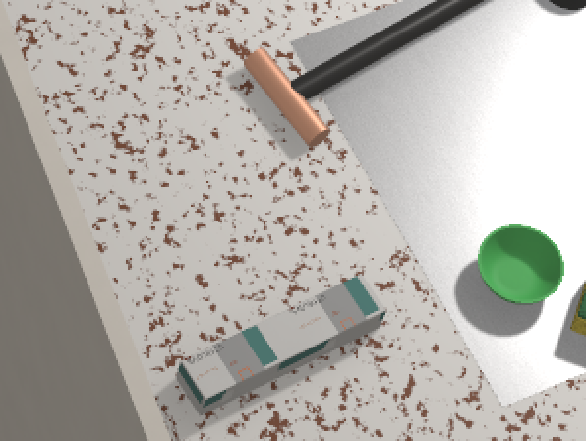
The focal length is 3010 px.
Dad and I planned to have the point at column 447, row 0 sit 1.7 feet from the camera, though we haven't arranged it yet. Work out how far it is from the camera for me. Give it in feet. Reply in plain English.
The camera sees the point at column 447, row 0 at a depth of 10.1 feet.
